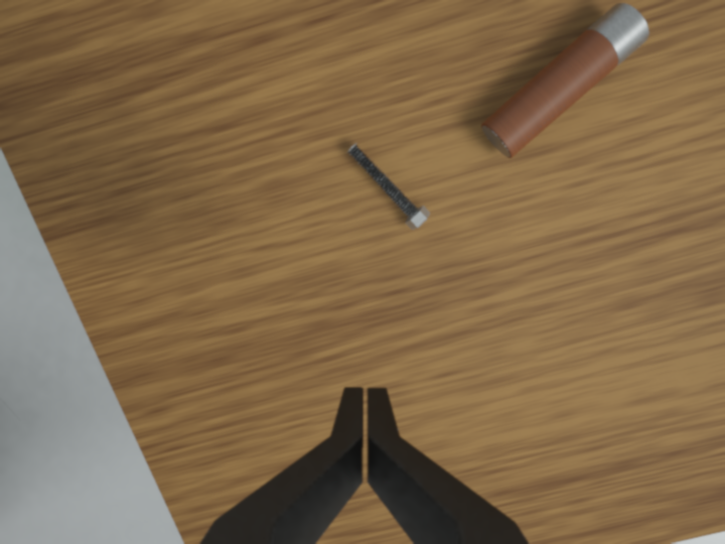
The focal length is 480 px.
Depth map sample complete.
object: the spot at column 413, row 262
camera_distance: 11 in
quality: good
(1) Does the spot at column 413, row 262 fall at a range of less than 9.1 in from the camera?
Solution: no
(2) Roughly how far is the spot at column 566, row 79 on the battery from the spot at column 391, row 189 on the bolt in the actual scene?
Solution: 4 in
